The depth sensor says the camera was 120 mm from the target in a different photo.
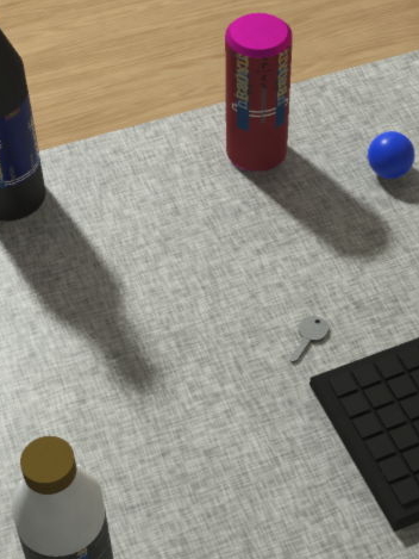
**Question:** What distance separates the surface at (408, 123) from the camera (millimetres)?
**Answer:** 1062

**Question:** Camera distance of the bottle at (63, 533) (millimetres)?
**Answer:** 685

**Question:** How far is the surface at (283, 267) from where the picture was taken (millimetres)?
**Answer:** 959

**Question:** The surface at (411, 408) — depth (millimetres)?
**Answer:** 853

